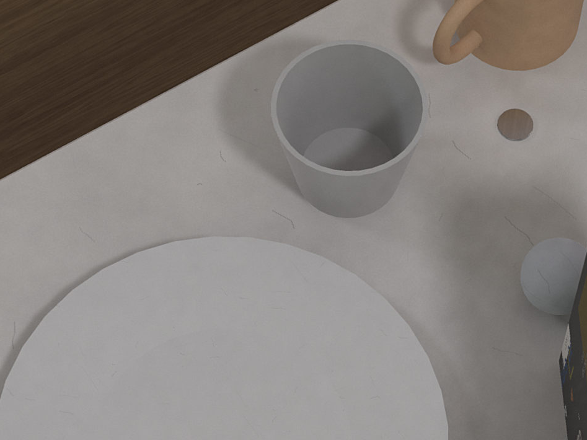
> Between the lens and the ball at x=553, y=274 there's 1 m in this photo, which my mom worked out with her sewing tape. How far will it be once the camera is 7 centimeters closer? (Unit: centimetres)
93 centimeters
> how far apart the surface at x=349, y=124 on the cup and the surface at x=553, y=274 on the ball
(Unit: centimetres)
around 14.2 centimeters
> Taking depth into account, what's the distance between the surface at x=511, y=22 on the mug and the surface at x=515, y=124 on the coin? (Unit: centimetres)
around 5.6 centimeters
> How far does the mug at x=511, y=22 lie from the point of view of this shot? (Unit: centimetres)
around 105.3 centimeters
